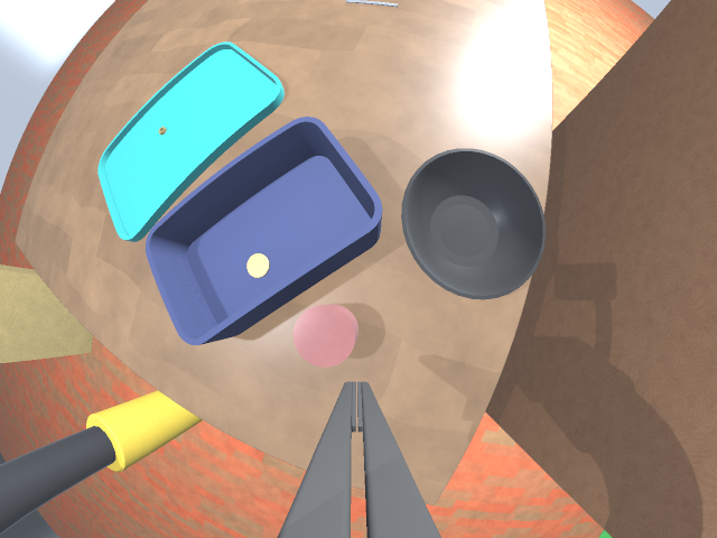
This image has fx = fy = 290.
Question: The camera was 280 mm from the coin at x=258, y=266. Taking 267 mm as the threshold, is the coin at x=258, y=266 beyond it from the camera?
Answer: Yes

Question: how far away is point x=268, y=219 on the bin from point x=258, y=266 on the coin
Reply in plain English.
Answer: Straight line: 51 mm.

